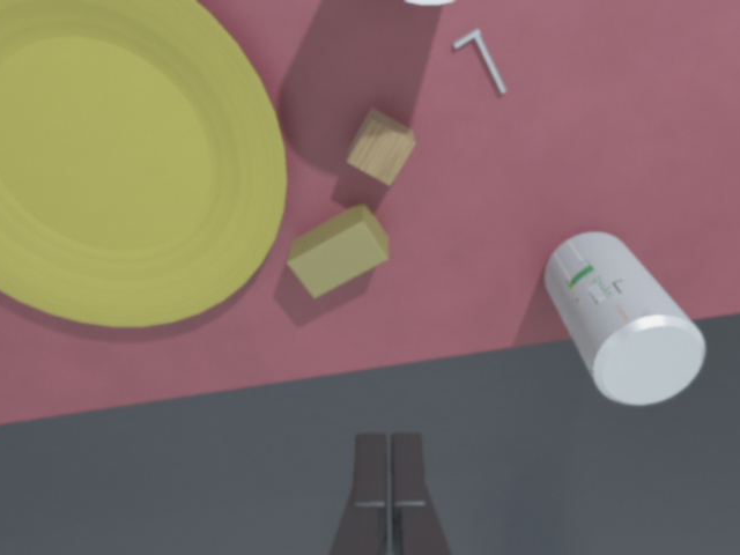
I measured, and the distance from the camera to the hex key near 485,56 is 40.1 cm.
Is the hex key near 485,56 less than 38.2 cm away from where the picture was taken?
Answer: No.
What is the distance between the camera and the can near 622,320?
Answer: The can near 622,320 has a depth from the camera of 36.2 cm.
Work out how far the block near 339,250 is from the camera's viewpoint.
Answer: The block near 339,250 is at a depth of 43.3 cm.
